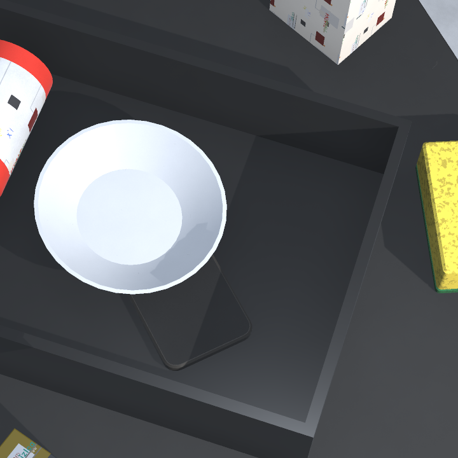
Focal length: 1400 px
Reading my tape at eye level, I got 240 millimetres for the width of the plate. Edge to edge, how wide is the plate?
240 millimetres
